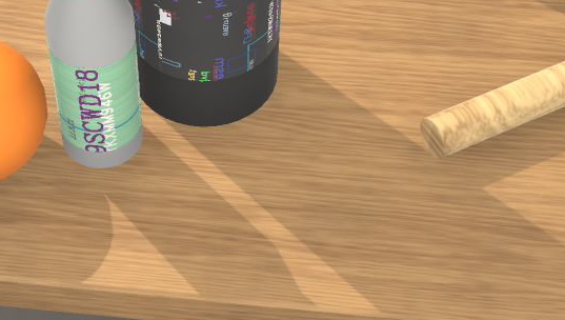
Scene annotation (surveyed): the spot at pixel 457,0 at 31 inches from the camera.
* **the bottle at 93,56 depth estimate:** 24.9 inches
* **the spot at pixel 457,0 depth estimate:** 31 inches
